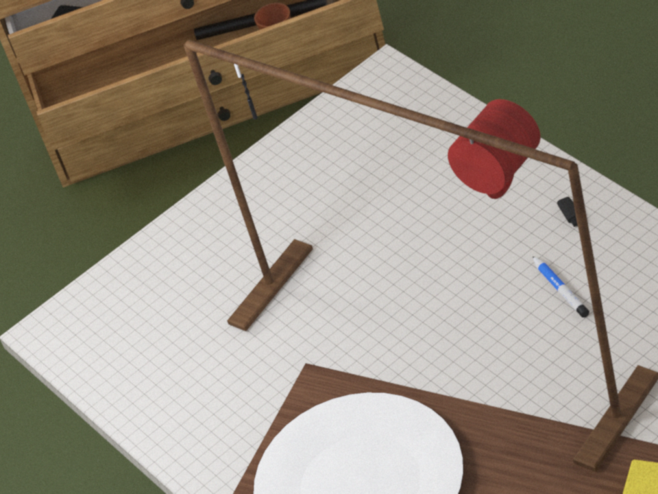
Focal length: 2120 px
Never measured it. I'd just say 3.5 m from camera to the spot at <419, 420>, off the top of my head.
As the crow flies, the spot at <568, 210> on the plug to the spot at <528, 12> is 1.77 m.
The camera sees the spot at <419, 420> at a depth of 2.62 m.
